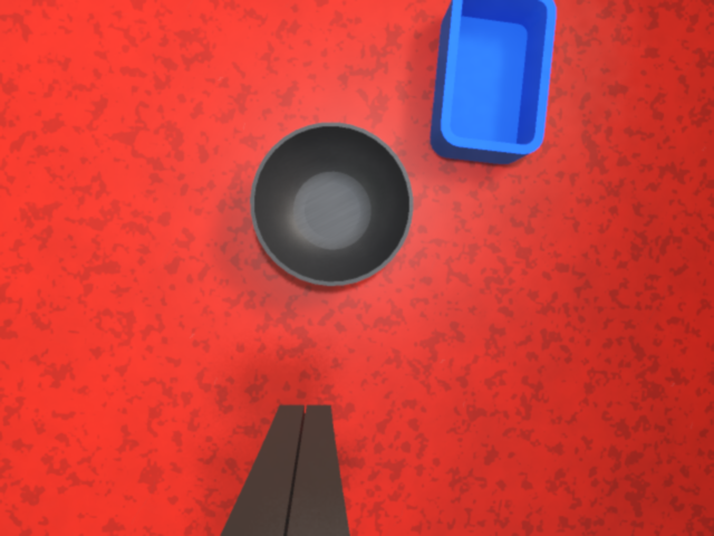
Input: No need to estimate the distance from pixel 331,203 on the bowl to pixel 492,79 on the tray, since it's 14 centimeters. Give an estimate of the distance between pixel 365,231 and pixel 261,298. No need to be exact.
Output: around 8 centimeters
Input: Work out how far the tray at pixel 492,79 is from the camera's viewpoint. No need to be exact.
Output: around 28 centimeters
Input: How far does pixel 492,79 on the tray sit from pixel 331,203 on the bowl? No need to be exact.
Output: 14 centimeters
